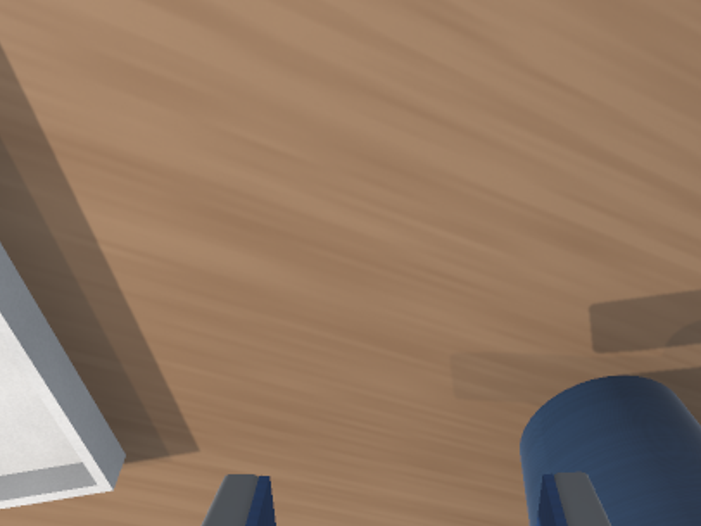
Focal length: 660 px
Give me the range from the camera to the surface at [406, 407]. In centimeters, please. It's about 18.8 centimeters away.
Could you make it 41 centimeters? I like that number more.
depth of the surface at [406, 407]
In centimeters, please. Maybe 18.8 centimeters.
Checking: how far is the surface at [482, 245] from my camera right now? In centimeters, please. Somewhere near 15.9 centimeters.
